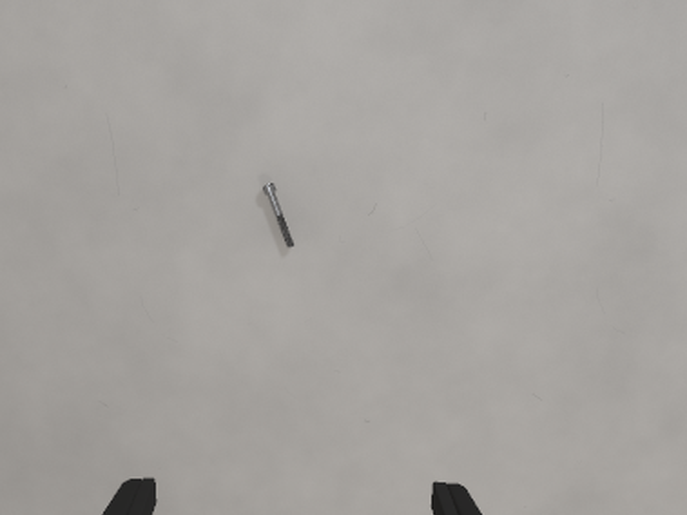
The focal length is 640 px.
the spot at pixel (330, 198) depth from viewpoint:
32.4 cm
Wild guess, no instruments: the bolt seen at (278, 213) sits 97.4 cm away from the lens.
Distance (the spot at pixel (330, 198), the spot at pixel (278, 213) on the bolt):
2.8 cm
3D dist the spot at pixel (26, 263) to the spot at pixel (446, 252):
21.9 cm
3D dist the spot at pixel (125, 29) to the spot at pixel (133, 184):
7.2 cm
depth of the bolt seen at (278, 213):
31.9 cm
